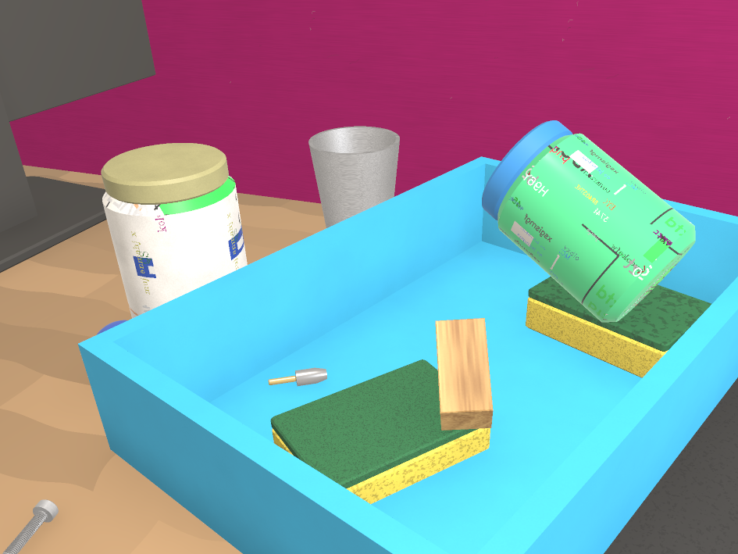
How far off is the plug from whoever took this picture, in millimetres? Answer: About 465 mm
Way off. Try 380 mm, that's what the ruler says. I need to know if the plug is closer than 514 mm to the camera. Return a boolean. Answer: True
